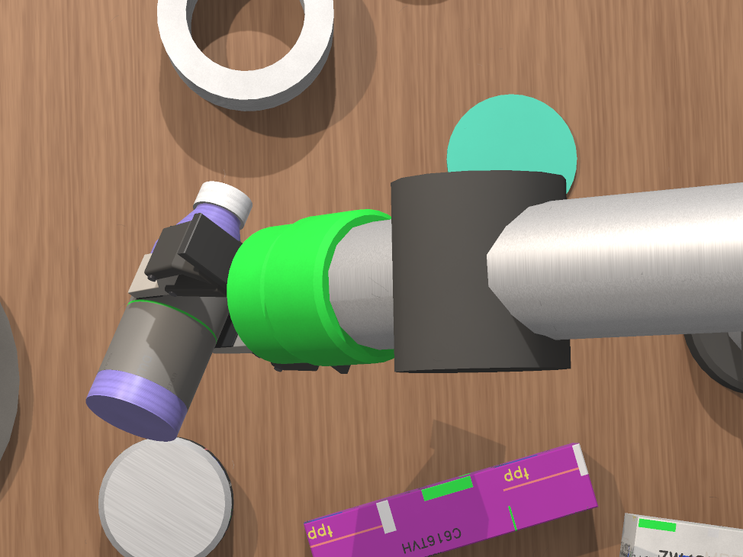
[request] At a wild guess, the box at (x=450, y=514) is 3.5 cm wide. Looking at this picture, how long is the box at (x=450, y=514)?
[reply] 18.2 cm
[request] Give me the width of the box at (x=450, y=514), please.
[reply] 4.3 cm
